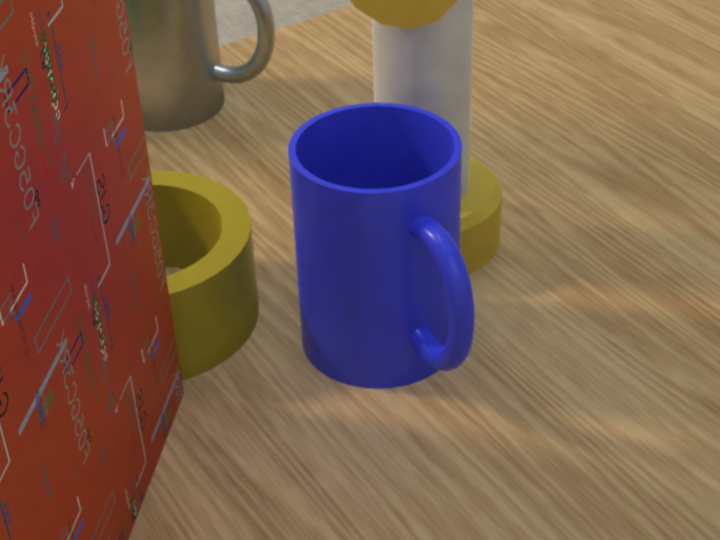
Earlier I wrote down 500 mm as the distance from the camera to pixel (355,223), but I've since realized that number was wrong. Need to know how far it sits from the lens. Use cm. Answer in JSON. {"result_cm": 50.3}
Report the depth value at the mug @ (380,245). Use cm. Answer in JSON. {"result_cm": 50.8}
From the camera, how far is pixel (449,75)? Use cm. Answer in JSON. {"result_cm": 56.3}
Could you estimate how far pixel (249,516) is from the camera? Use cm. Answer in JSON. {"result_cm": 49.6}
